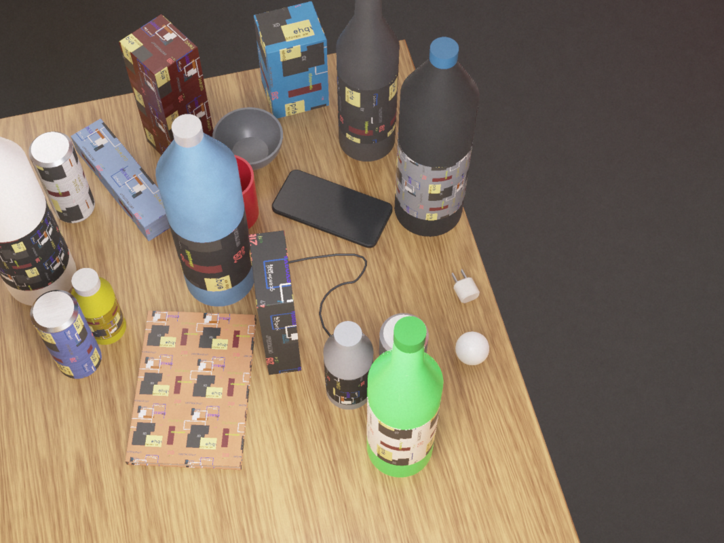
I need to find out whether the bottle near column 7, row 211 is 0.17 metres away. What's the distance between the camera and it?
1.18 metres.

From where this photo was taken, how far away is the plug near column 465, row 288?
The camera is 1.35 metres from the plug near column 465, row 288.

